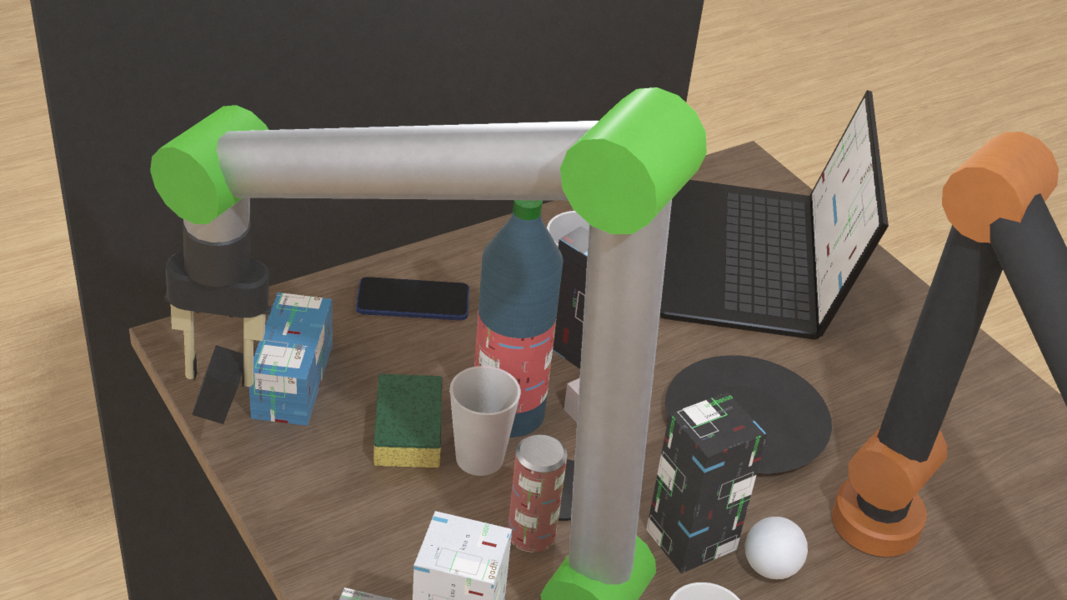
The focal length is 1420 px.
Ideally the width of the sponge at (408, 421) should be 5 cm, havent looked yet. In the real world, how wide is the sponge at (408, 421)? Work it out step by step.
Depth ≈ 161.2 cm
Edges: (375, 419), (440, 421)
Size in pixels = sqrt((440 - 375)^2 + (421 - 419)^2) = 65 px
Actual size = depth * size in pixels / focal length = 161.2 * 65 / 1420 = 7.4 cm
